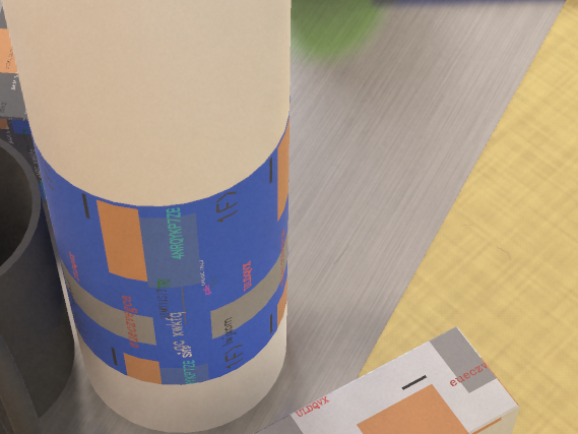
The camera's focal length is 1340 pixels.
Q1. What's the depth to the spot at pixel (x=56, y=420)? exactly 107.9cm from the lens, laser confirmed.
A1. 107.9cm.

